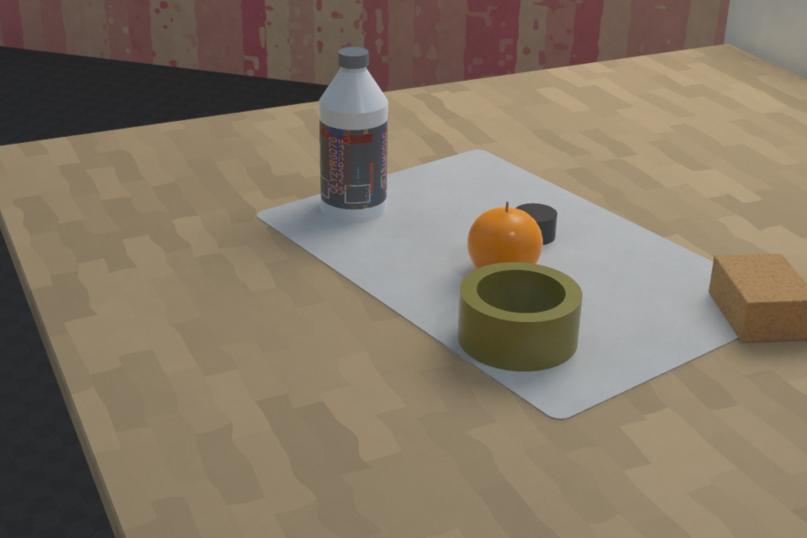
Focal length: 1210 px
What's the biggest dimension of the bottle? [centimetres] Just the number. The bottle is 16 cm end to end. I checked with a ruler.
16

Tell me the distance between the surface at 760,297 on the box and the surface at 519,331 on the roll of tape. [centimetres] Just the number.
20

